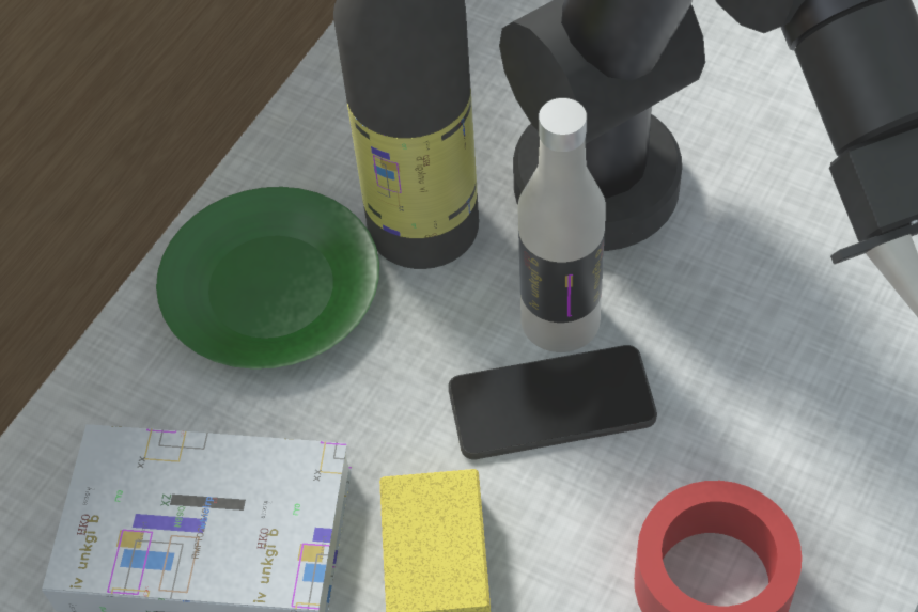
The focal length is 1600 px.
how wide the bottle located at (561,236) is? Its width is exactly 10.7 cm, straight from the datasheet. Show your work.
Real size = 10.7 cm (as stated)
Answer: 10.7 cm
